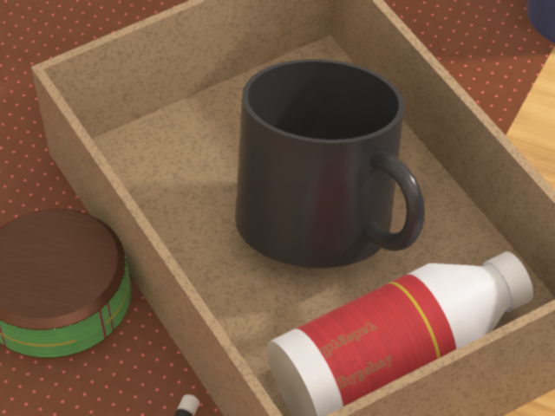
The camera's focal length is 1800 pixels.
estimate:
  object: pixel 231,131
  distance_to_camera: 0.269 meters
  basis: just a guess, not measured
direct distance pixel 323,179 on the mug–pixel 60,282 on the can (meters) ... 0.156
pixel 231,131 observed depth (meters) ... 1.095
